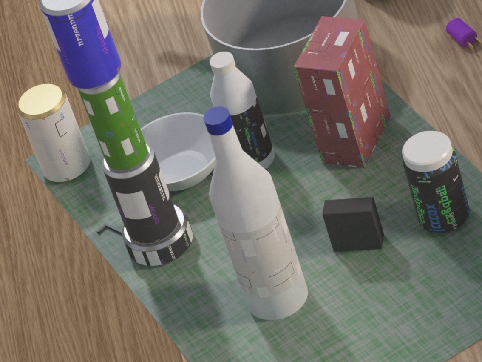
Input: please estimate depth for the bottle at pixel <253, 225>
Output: About 2.81 meters.
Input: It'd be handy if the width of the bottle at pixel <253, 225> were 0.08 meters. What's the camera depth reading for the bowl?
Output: I'd estimate 3.17 meters.
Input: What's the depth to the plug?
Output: It's about 3.19 meters away.
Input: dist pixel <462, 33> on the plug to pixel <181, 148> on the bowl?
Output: Around 0.4 meters.
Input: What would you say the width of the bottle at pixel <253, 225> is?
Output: Somewhere near 0.07 meters.
